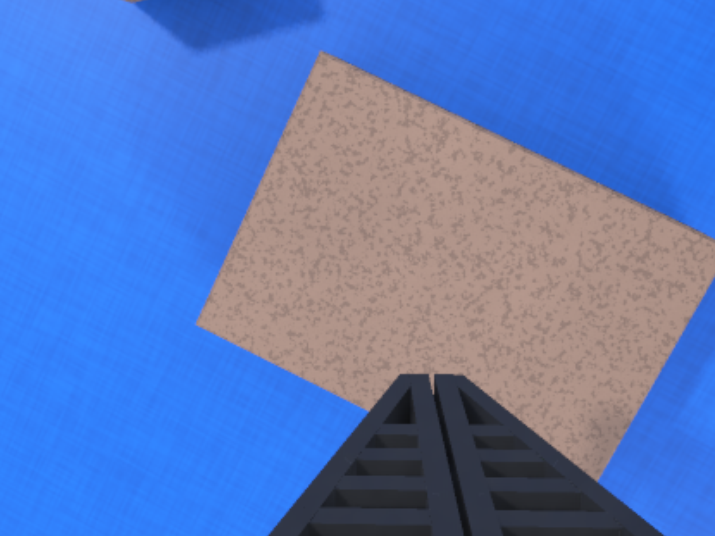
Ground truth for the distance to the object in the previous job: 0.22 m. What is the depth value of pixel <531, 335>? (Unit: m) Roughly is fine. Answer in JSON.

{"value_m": 0.22}

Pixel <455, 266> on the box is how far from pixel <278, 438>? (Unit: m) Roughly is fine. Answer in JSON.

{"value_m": 0.09}

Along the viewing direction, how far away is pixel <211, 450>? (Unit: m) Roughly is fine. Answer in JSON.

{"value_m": 0.27}

